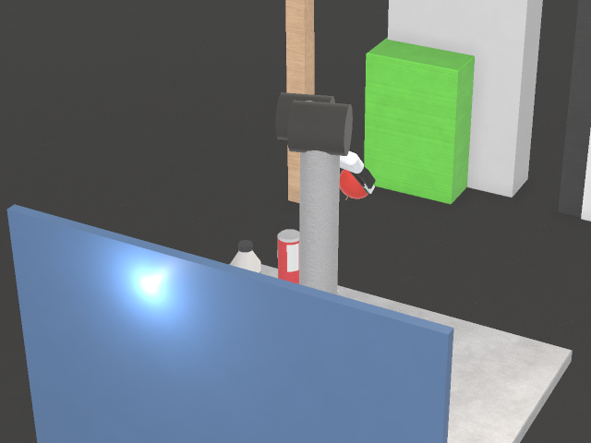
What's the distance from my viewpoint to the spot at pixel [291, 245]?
around 287 centimeters
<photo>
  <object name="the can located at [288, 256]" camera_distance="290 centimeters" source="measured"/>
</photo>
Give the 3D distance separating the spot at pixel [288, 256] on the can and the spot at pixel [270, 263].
around 182 centimeters
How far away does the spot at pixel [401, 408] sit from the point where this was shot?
around 208 centimeters
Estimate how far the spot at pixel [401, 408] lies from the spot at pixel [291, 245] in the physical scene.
around 86 centimeters
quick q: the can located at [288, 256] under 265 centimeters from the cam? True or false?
false
